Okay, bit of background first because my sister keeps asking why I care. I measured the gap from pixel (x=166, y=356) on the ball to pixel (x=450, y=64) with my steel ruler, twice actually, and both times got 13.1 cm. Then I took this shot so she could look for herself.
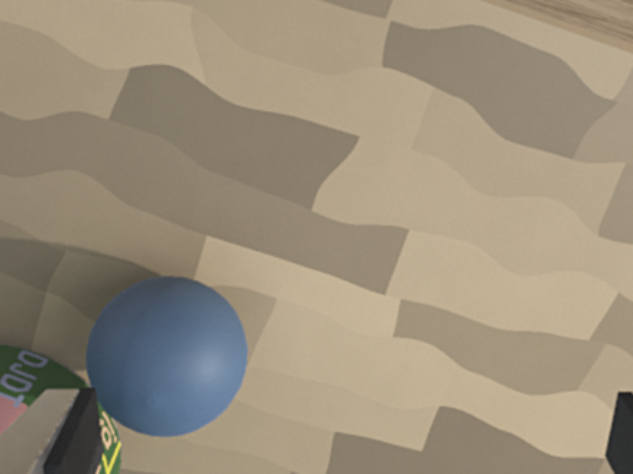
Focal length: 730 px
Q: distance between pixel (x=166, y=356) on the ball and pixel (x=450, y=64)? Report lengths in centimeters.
13.1 cm
